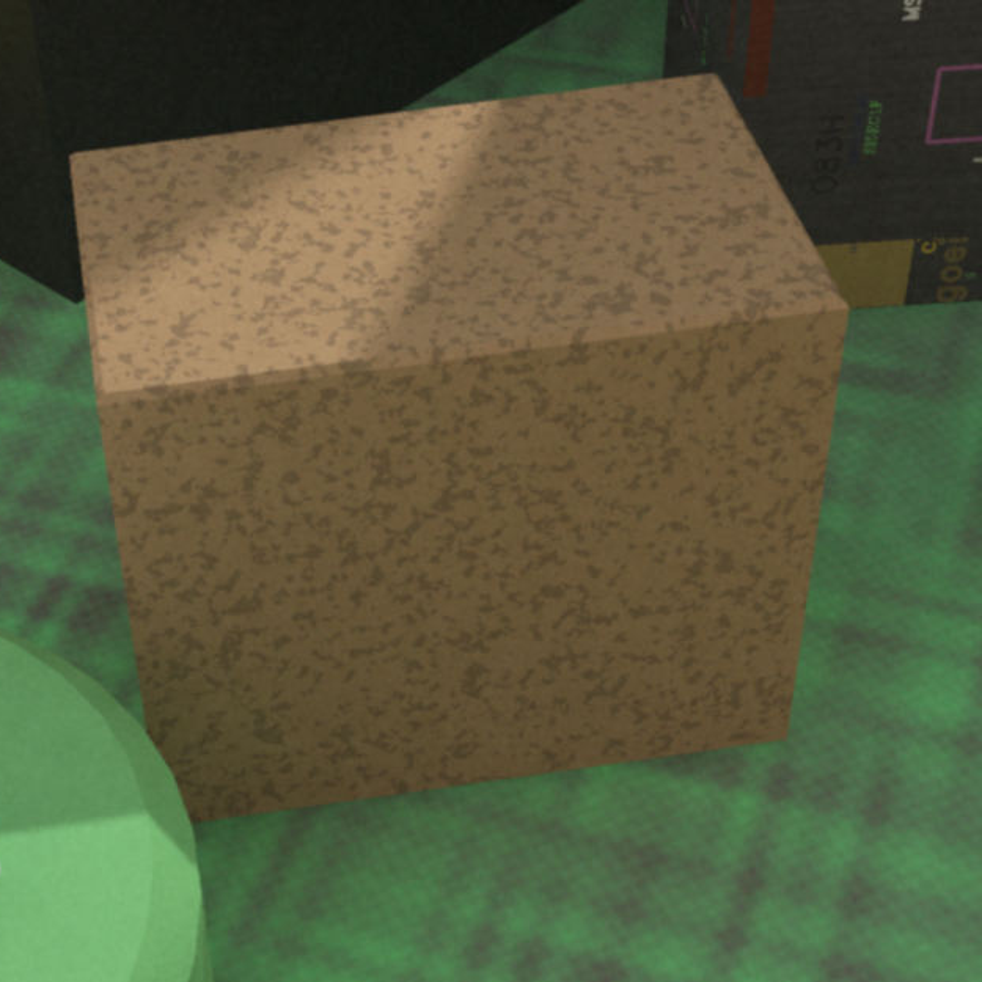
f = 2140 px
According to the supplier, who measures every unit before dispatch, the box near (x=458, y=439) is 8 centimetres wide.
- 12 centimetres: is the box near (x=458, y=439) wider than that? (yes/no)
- No
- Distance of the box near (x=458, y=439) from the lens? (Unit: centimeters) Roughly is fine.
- 23 centimetres
